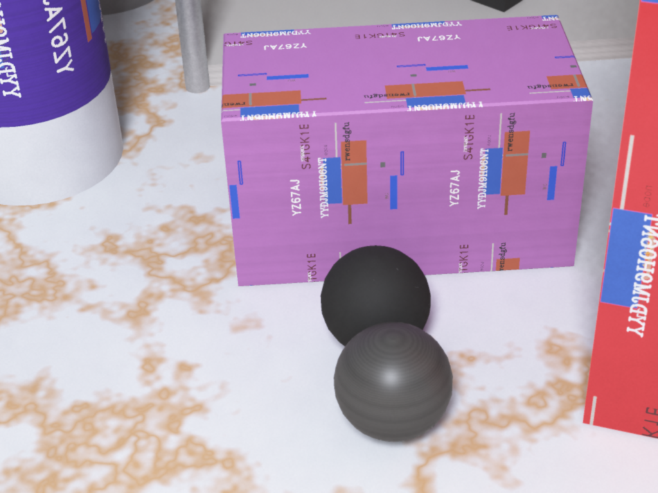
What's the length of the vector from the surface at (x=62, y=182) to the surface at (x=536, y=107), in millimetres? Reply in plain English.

They're about 210 millimeters apart.

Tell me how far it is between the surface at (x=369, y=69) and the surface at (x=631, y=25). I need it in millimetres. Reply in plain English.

Straight line: 209 millimeters.

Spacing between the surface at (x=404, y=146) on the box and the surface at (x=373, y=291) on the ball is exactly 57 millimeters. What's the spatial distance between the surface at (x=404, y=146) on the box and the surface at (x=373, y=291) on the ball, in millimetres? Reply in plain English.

57 millimeters

